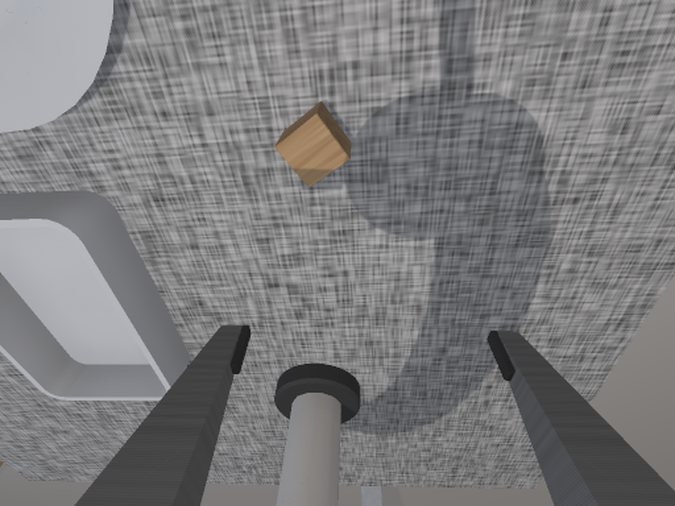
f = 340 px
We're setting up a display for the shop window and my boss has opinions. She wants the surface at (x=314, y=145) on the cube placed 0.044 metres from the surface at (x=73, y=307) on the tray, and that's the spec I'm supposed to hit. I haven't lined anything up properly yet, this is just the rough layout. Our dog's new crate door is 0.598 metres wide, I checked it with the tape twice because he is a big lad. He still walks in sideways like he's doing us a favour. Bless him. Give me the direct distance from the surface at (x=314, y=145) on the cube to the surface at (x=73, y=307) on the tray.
around 0.276 metres
